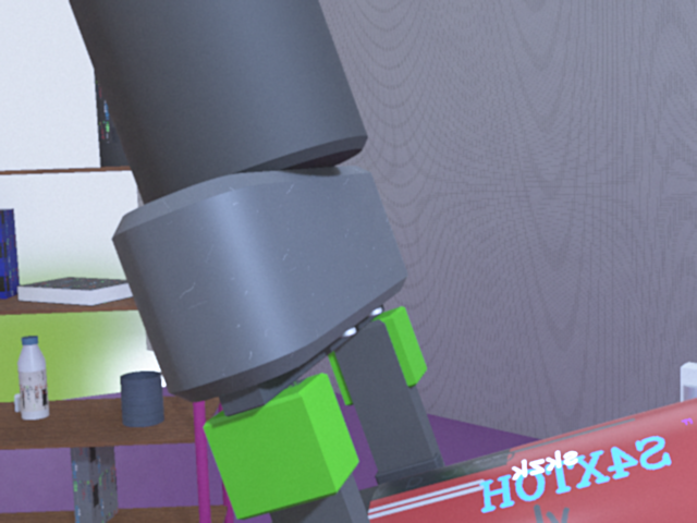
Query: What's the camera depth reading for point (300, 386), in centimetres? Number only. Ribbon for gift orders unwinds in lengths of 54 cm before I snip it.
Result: 22.7
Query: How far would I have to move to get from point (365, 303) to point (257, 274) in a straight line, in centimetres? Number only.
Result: 6.5
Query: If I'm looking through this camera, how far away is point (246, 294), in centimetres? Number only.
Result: 20.8
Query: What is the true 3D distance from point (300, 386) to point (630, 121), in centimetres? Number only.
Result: 324.7
